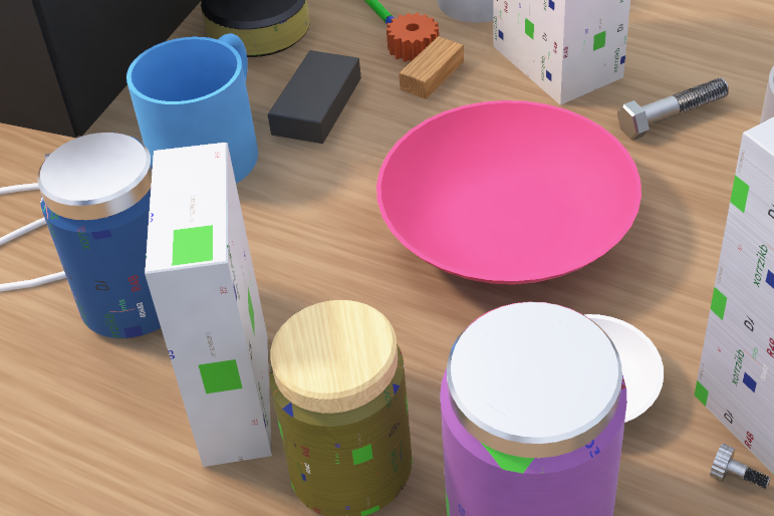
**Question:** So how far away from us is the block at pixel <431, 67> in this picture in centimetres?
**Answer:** That's 87.3 centimetres.

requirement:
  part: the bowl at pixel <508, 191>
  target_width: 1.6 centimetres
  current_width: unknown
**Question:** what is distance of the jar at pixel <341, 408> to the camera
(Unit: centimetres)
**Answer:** The camera is 53.4 centimetres from the jar at pixel <341, 408>.

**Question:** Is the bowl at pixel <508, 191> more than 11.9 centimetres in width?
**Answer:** yep

